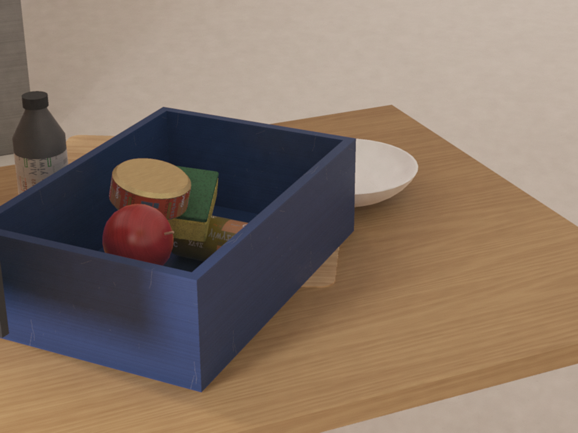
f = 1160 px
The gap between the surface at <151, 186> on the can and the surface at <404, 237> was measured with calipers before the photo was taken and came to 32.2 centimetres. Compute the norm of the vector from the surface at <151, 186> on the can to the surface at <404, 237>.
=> 32.2 centimetres
